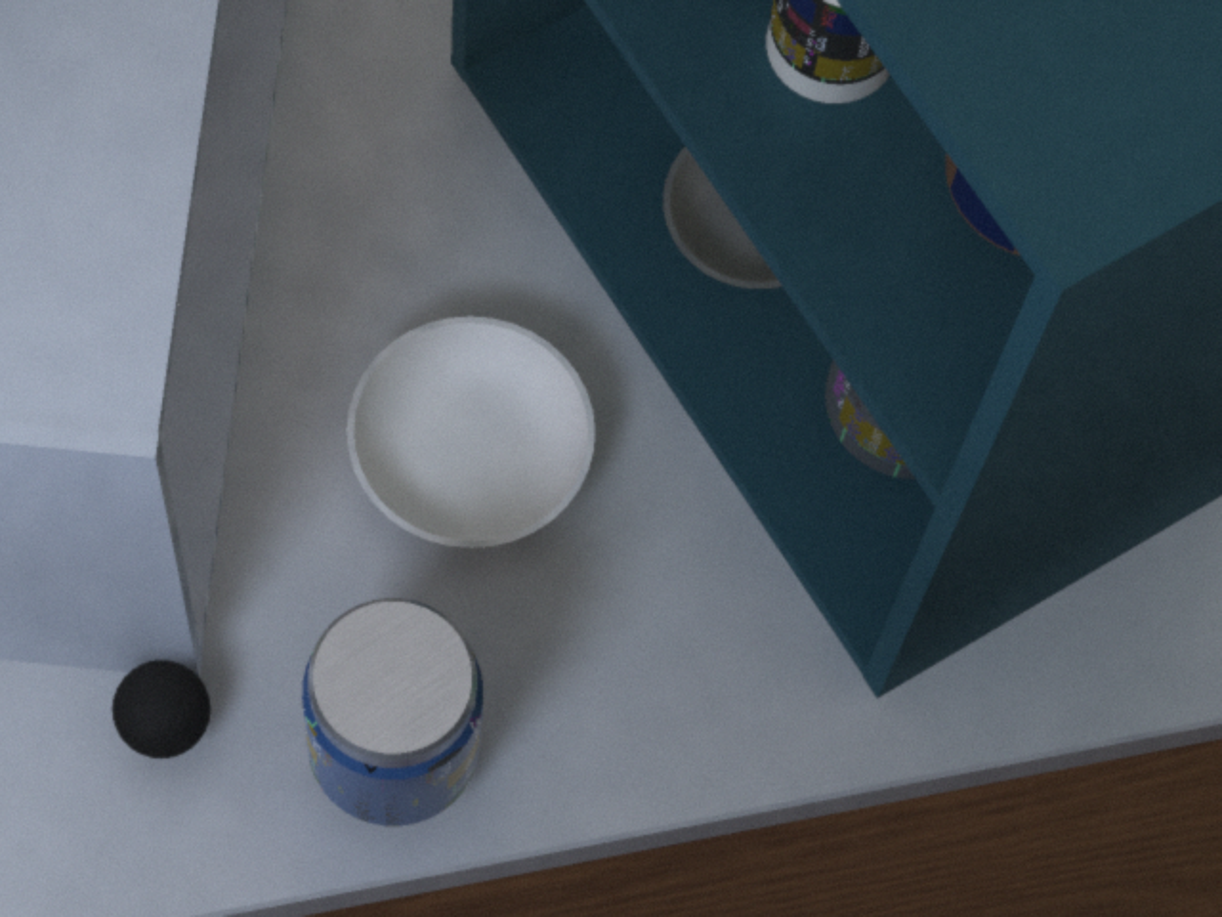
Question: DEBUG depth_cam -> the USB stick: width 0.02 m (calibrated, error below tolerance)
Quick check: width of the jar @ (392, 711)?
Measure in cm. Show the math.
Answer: Distance ~ 127.9 cm
Edges: (304, 711), (482, 711)
Size in the image = 482 - 304 = 178 px
Focal length ~ 3340 px
Physical size = distance * size in the image / focal length = 127.9 * 178 / 3340 = 6.8 cm
